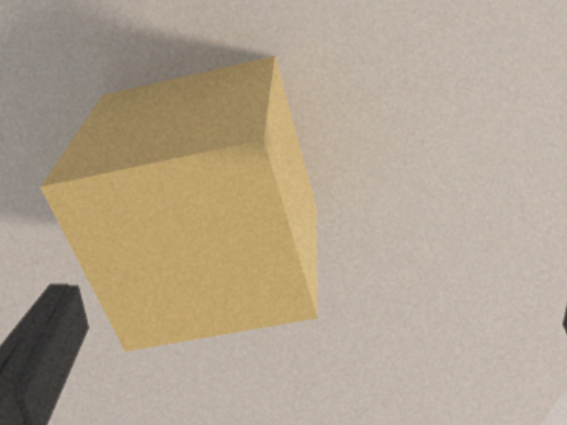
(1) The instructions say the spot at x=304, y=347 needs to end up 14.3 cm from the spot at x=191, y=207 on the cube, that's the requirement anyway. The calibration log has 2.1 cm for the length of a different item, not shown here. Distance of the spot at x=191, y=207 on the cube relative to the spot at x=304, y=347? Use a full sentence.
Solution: The distance from the spot at x=191, y=207 on the cube to the spot at x=304, y=347 is 12.6 cm.
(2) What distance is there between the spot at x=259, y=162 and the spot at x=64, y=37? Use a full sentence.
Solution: The spot at x=259, y=162 and the spot at x=64, y=37 are 8.9 cm apart.
